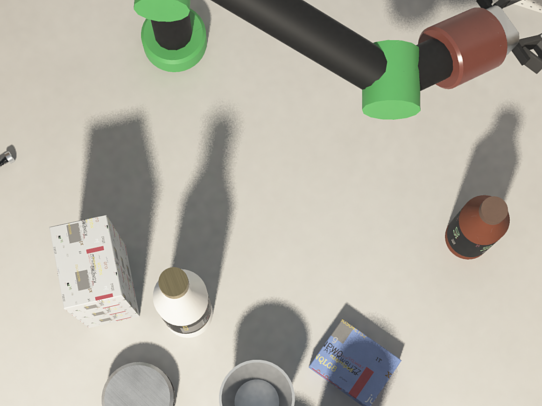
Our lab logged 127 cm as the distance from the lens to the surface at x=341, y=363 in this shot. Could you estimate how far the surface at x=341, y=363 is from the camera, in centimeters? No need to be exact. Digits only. 127
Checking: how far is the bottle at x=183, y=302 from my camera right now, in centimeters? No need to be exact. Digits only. 112
